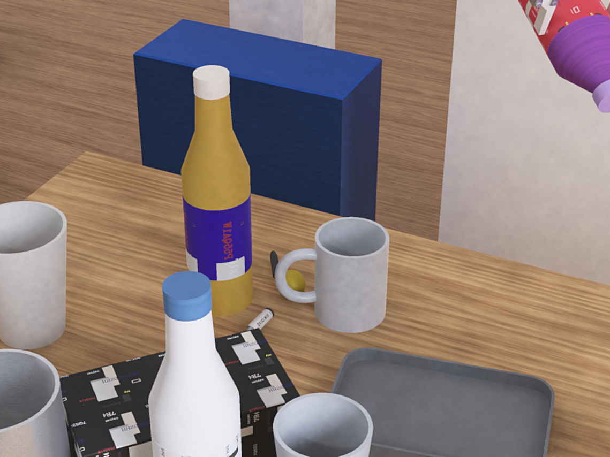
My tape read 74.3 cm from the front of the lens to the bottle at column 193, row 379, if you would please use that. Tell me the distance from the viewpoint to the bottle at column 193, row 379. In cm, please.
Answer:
74.3 cm
